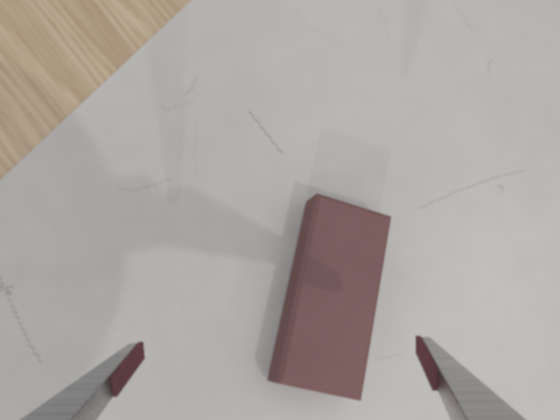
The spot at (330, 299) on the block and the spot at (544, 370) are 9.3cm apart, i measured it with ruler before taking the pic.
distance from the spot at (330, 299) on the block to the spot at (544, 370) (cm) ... 9.3
